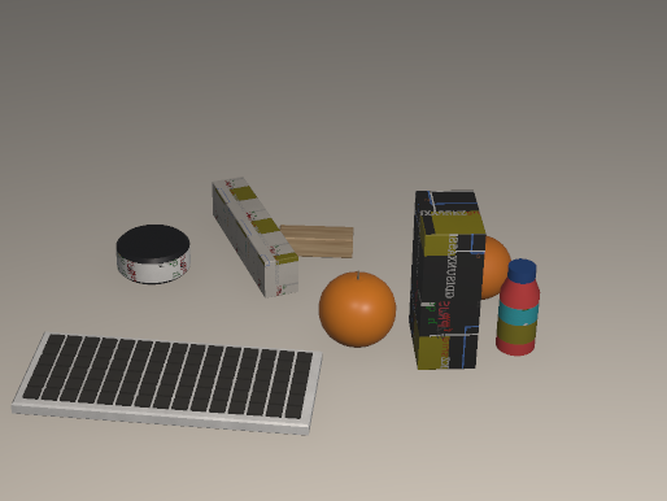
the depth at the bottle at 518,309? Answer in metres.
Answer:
1.64
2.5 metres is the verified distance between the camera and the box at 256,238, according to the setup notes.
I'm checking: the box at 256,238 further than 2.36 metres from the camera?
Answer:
Yes.
